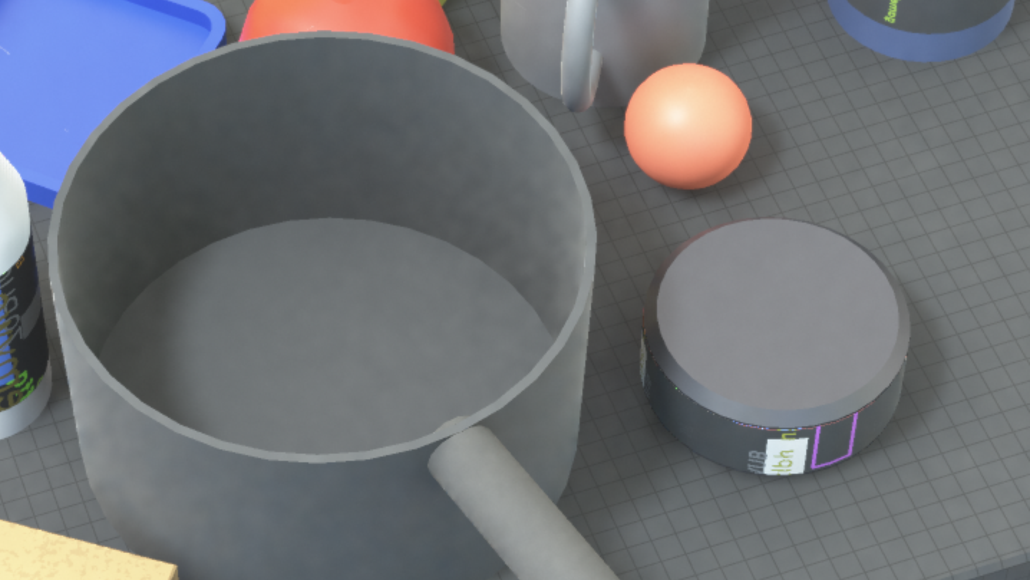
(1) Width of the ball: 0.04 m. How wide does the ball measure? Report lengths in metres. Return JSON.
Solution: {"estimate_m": 0.04}
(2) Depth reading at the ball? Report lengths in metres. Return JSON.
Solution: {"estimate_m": 1.17}
